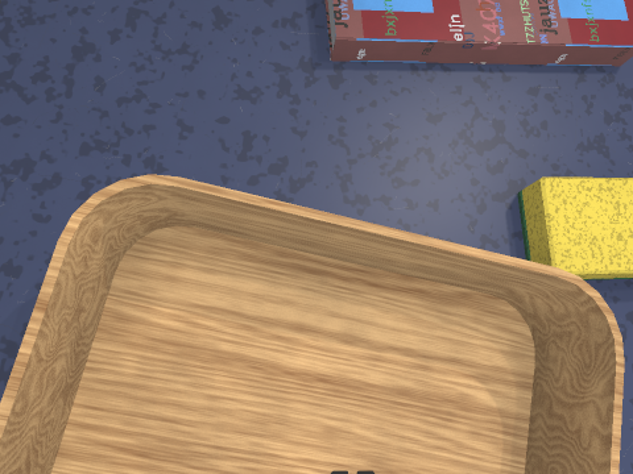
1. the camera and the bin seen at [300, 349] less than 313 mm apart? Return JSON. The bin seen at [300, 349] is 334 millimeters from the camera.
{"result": false}
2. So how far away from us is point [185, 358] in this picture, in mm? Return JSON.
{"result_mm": 325}
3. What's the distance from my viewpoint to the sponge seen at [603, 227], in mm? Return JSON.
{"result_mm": 344}
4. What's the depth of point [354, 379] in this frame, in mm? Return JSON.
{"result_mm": 333}
